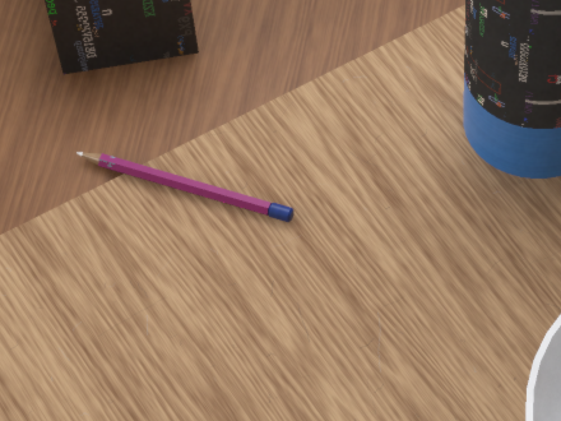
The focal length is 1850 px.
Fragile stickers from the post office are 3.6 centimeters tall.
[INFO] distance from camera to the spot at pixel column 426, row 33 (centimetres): 100
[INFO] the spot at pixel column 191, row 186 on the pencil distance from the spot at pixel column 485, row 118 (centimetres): 15.1
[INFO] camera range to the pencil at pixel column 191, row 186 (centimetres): 94.1
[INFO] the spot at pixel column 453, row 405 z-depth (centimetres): 86.3
